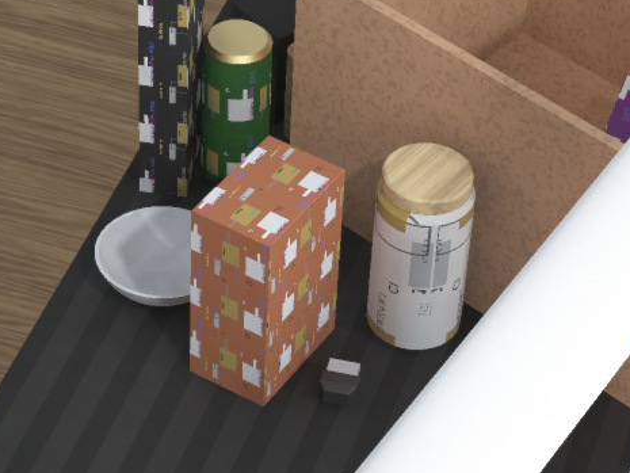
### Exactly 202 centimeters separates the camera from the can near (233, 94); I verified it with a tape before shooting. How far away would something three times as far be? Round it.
That would be 606 centimeters.

